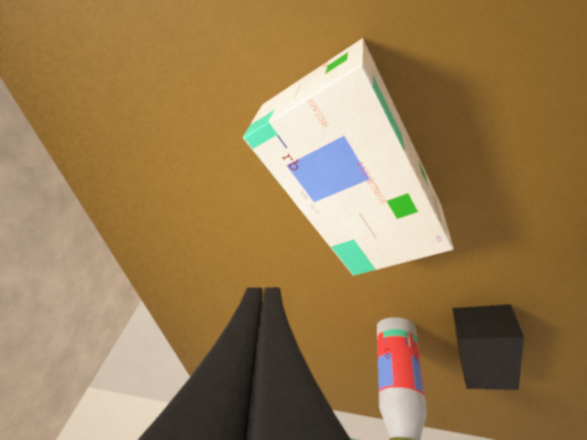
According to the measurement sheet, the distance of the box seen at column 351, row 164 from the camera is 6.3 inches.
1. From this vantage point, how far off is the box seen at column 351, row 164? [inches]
6.3
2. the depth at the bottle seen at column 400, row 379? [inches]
11
